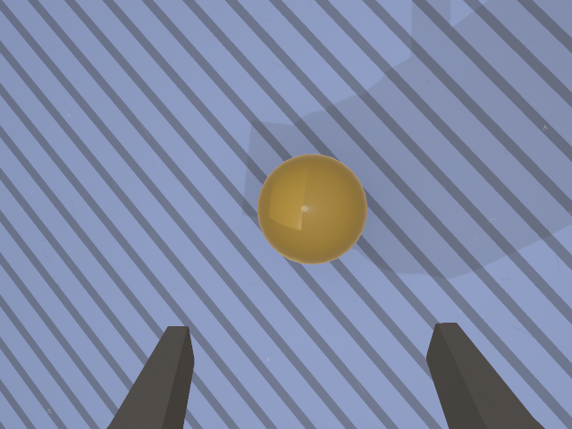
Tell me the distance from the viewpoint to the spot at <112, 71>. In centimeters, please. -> ~20.2 cm
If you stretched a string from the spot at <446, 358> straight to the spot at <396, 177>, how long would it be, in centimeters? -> ~8.5 cm
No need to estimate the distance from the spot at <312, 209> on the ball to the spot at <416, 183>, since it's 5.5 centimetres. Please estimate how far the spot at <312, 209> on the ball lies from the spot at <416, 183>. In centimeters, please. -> 5.5 cm
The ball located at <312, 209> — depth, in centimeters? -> ~13.2 cm
